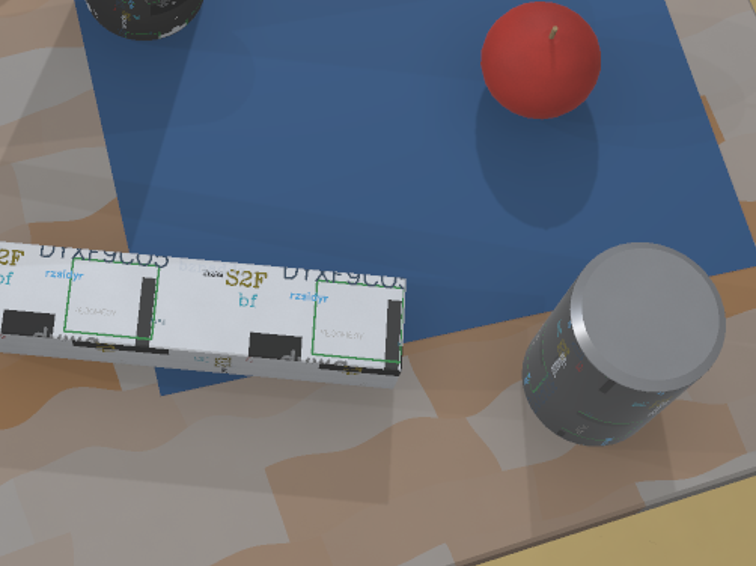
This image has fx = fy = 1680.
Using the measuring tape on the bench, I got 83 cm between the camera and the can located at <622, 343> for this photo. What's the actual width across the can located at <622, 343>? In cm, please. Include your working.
Distance = 83.0 cm (from the question)
Edge pixels: (568, 292), (673, 397)
Size in pixels = sqrt((673 - 568)^2 + (397 - 292)^2) = 148 px
Actual size = distance * size in pixels / focal length = 83.0 * 148 / 1680 = 7.3 cm
